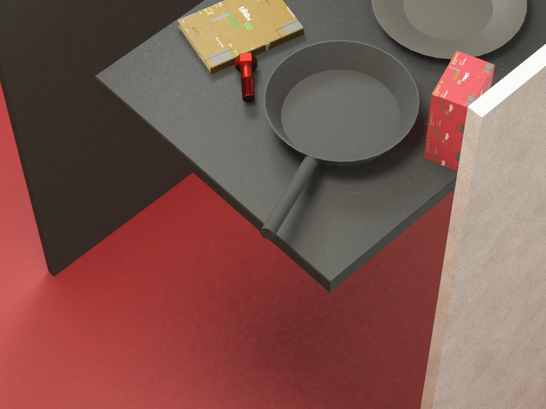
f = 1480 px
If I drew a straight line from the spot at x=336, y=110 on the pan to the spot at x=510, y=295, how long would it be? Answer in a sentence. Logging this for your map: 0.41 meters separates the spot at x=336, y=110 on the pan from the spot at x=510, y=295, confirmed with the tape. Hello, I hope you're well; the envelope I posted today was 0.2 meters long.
It comes to 0.41 meters.

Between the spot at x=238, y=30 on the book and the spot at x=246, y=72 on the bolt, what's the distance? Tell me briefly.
0.09 meters

